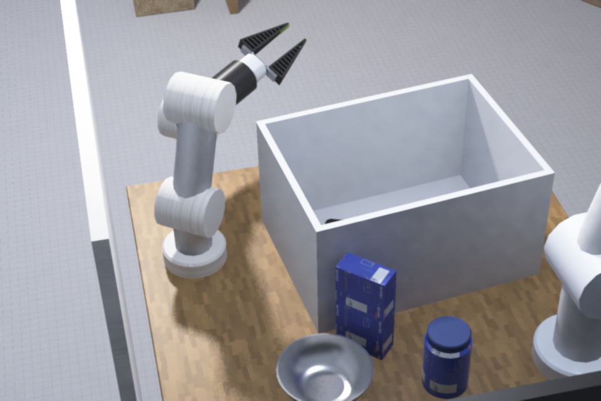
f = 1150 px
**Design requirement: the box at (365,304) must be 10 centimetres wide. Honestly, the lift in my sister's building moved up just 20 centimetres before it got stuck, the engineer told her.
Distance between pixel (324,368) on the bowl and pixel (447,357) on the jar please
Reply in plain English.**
Between pixel (324,368) on the bowl and pixel (447,357) on the jar, the distance is 21 centimetres.

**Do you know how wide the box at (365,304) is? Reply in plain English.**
The width of the box at (365,304) is 9 centimetres.

